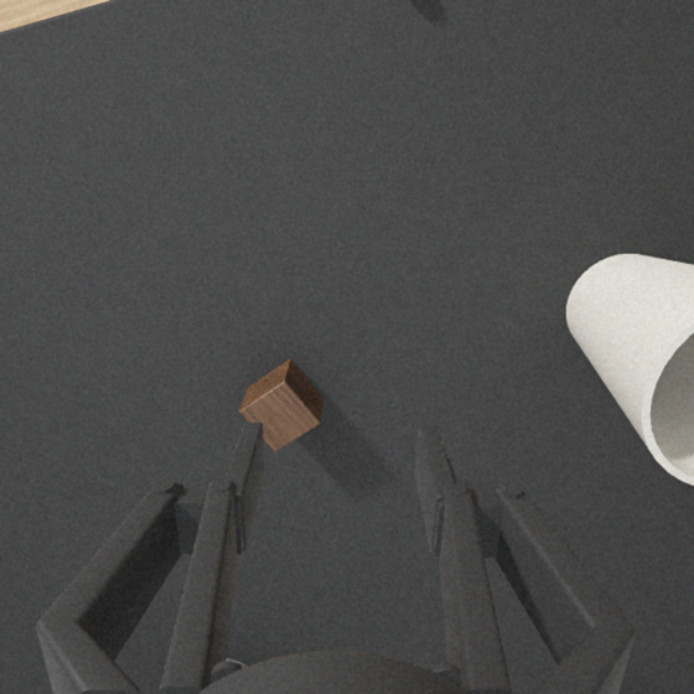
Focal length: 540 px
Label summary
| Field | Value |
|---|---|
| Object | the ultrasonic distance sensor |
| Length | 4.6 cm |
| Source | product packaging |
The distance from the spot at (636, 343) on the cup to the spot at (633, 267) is 6.2 cm.
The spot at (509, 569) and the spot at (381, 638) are 28.3 cm apart.
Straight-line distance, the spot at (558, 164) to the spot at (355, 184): 9.9 cm.
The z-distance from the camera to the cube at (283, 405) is 27.9 cm.
